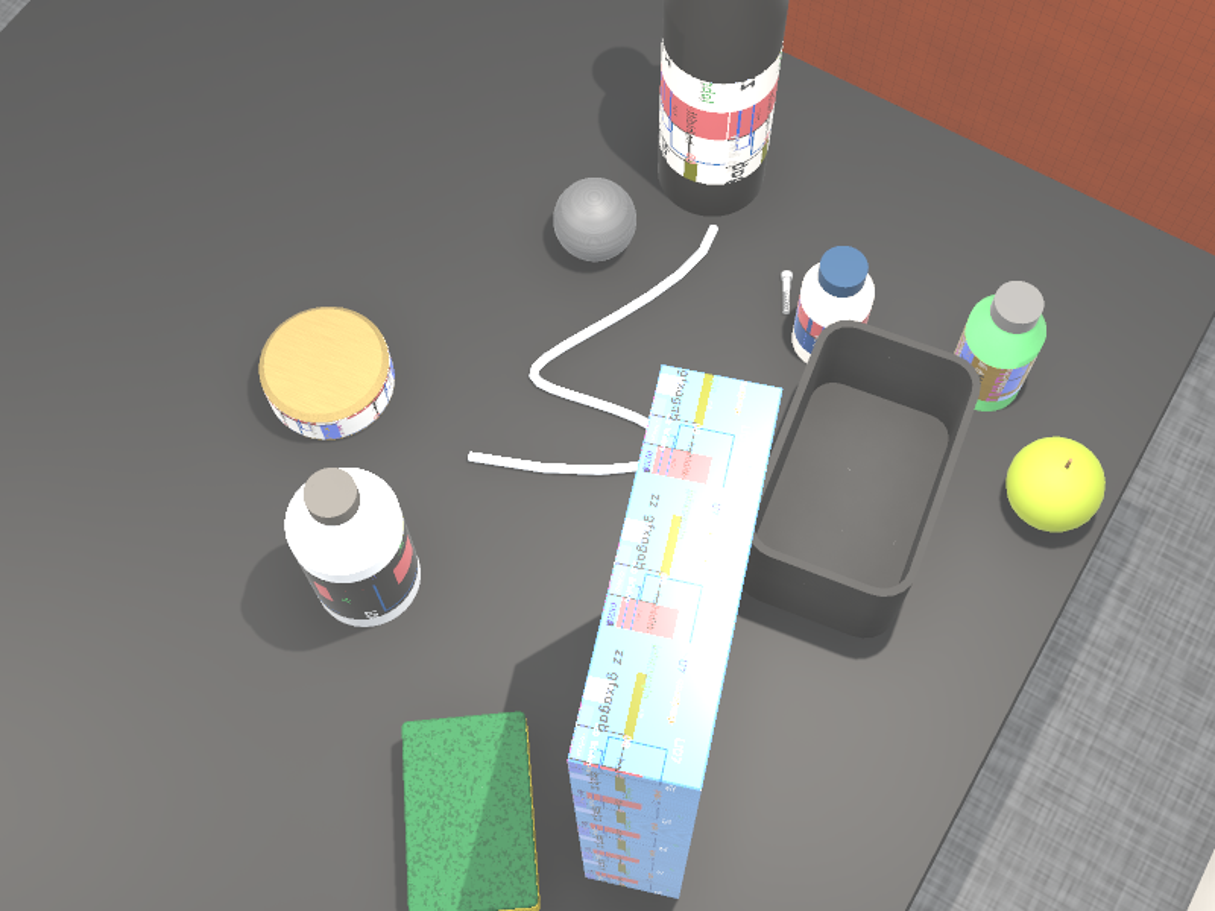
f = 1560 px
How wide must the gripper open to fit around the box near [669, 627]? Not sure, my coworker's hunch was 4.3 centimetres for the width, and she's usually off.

For the box near [669, 627], the width is 5.5 centimetres.

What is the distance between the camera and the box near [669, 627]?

The camera is separated from the box near [669, 627] by 65.8 centimetres.

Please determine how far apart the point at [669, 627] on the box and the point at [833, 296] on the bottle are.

As the crow flies, the point at [669, 627] on the box to the point at [833, 296] on the bottle is 38 centimetres.

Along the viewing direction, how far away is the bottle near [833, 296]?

Along the camera's viewing axis, the bottle near [833, 296] is 97.7 centimetres out.

